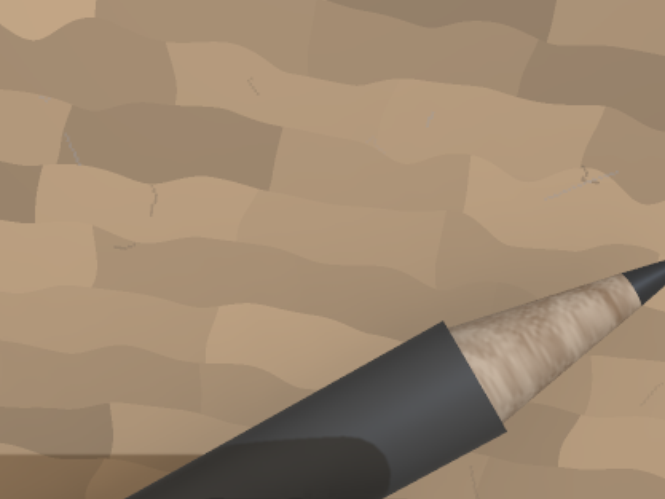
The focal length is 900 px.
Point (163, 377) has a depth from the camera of 5.3 inches.
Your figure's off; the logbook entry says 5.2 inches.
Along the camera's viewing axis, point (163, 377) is 5.2 inches out.
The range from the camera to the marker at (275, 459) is 4.7 inches.
